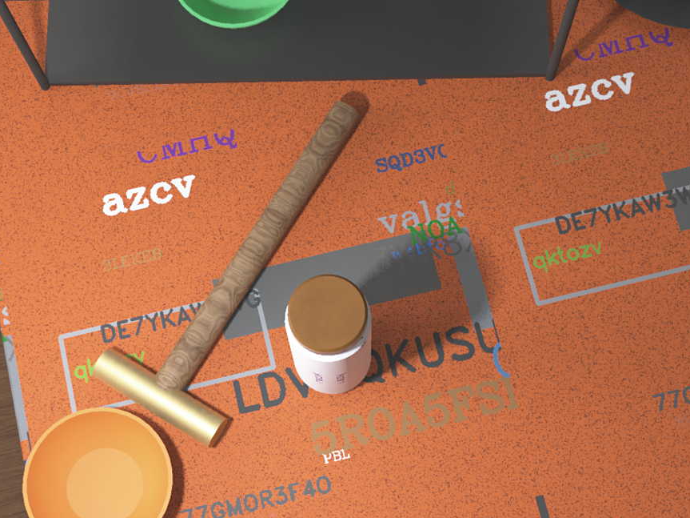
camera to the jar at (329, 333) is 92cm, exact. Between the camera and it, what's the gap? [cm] 92cm
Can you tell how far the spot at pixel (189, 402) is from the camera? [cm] approximately 102.9cm
